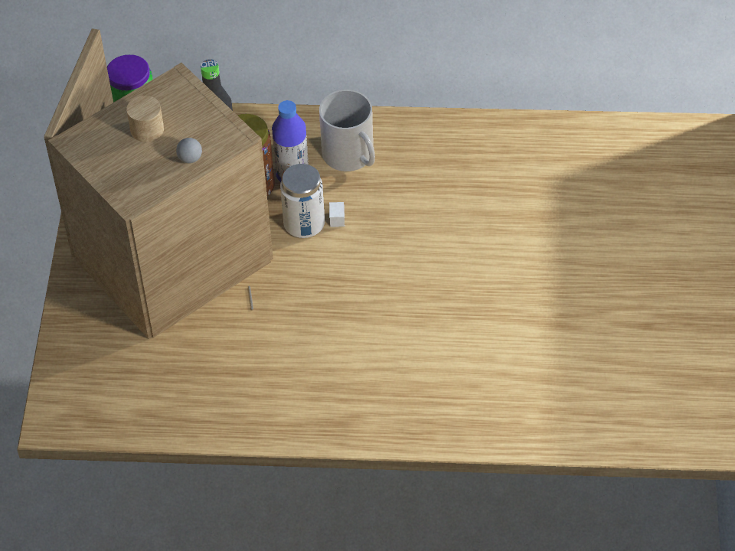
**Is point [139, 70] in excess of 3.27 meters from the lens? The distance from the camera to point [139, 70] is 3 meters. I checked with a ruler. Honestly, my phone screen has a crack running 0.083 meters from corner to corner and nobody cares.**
no

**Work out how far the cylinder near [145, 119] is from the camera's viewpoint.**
2.68 meters from the camera.

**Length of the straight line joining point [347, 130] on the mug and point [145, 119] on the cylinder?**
0.39 meters

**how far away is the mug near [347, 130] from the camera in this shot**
Depth: 2.96 meters.

